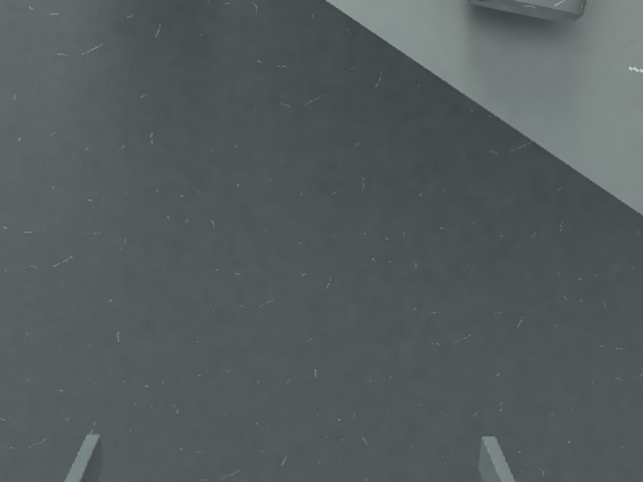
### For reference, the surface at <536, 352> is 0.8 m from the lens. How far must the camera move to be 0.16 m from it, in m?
0.64 m.

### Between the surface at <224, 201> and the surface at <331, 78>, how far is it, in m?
0.166 m.

